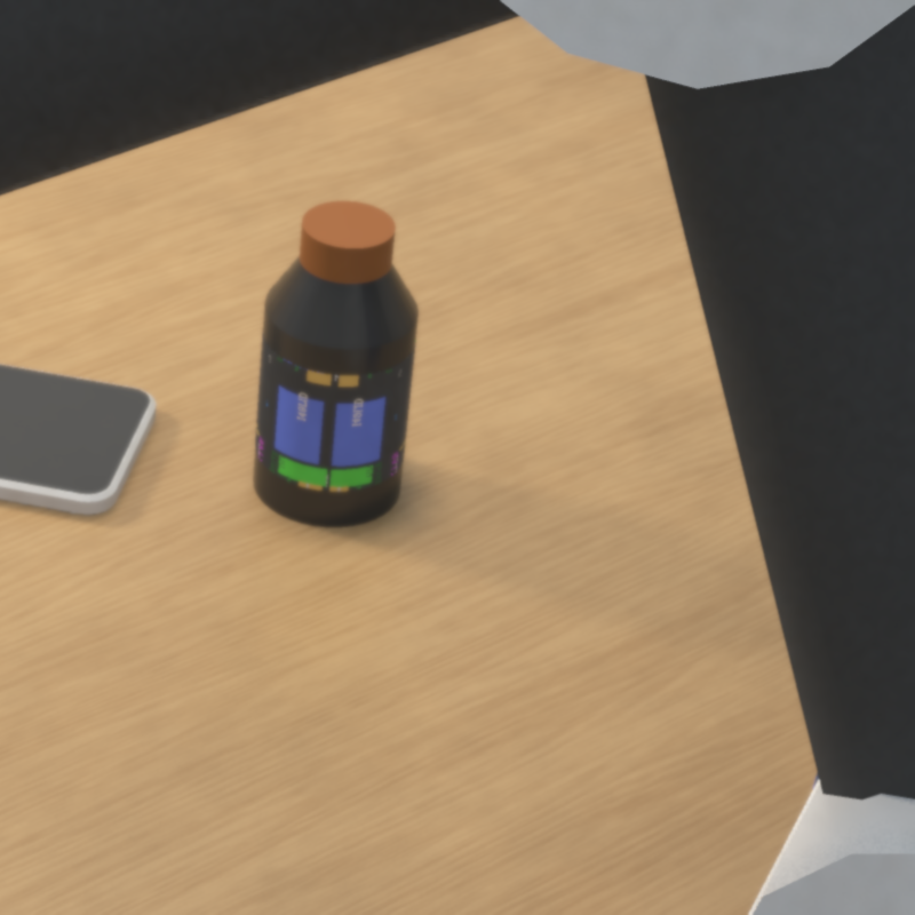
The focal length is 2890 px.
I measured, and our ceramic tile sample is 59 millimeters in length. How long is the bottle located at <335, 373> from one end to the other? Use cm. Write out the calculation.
Depth ≈ 94.2 cm
Edges: (323, 527), (350, 202)
Span in the image = √((350 − 323)² + (527 − 202)²) = 326 px
Physical span = depth × span in the image / focal length = 94.2 × 326 / 2890 = 10.6 cm
